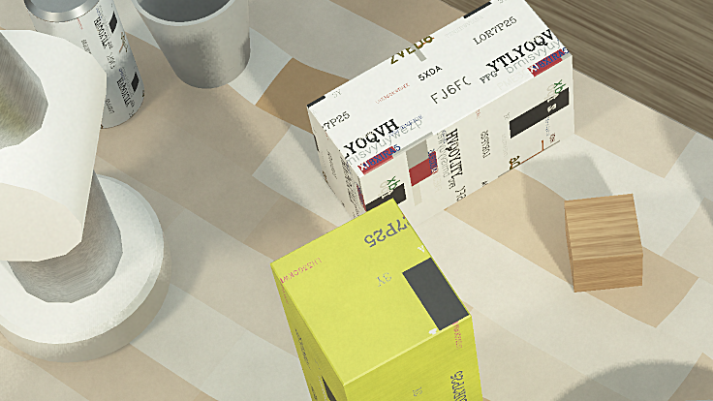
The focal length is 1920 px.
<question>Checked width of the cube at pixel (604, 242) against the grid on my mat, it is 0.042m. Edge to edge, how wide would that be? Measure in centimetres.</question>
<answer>4.2 cm</answer>
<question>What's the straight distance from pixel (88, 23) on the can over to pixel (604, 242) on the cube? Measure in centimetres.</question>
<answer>Straight line: 34.1 cm.</answer>
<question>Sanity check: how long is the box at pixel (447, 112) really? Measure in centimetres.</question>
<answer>17.3 cm.</answer>
